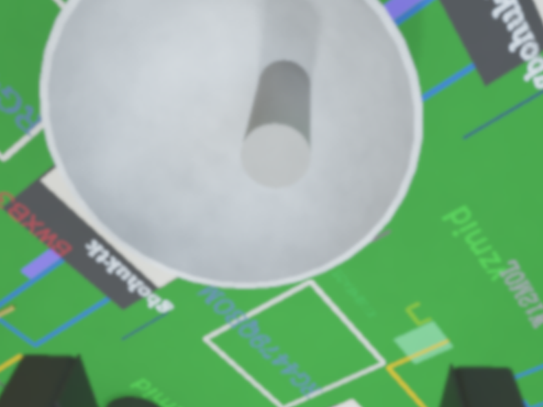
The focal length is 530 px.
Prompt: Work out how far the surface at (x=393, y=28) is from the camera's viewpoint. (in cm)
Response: 20.8 cm

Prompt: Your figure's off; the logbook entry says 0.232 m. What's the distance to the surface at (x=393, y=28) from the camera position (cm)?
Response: 23.2 cm

